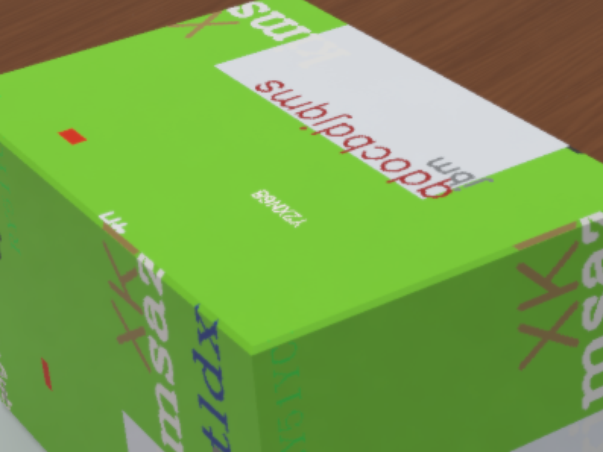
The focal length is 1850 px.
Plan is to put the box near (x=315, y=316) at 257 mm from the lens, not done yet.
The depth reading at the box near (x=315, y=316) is 265 mm.
